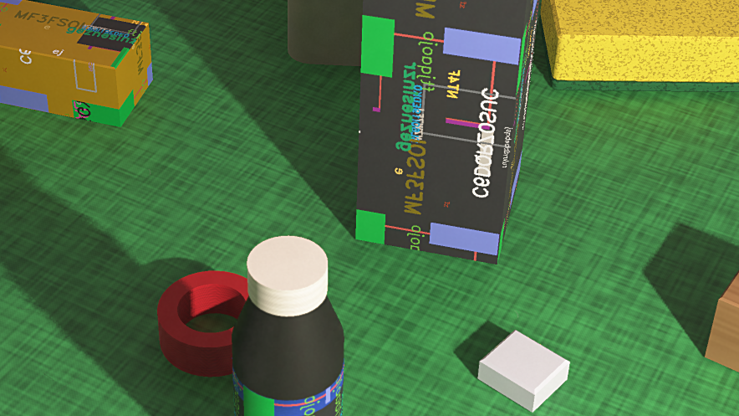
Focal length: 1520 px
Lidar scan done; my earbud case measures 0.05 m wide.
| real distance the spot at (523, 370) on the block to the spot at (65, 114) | 0.31 m |
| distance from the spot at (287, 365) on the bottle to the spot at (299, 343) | 0.01 m |
